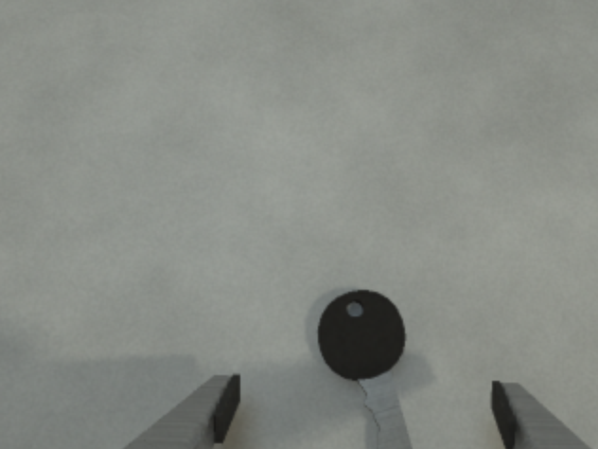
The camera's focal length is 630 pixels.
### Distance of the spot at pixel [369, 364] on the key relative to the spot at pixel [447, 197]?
4.8 cm or so.

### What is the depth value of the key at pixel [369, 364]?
14.7 cm, roughly.

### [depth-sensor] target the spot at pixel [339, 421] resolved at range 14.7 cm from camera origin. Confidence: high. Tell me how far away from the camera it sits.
It's 14.7 cm away.

